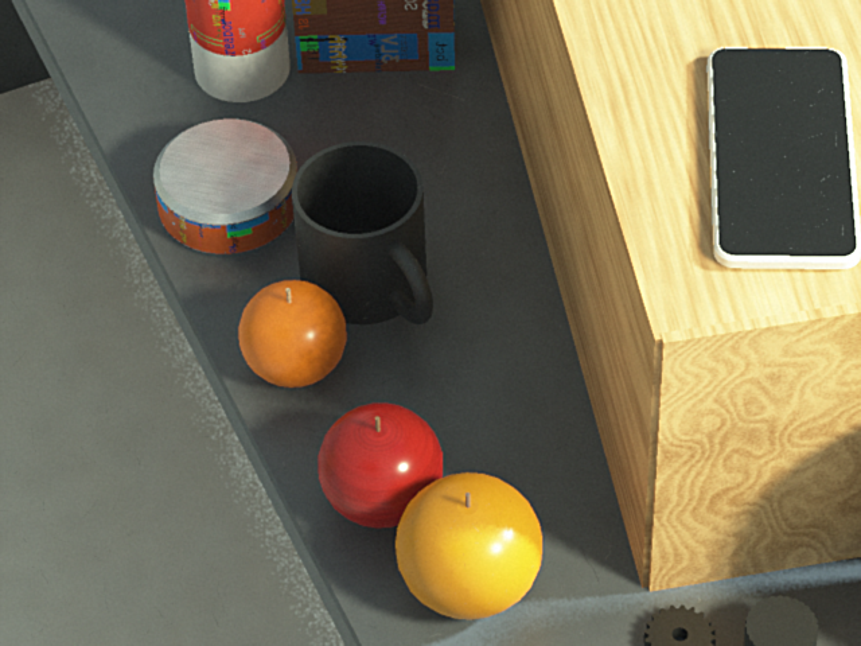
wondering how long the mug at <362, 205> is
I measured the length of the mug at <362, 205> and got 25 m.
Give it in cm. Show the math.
25 m can't be right, so I'll go by the picture.
Distance from the camera ≈ 160.2 cm
Opposite edges: (353, 141), (368, 324)
Size in pixels = sqrt((368 - 353)^2 + (324 - 141)^2) = 184 px
Focal length ≈ 2780 px
Actual size = distance from the camera * size in pixels / focal length = 160.2 * 184 / 2780 = 10.6 cm
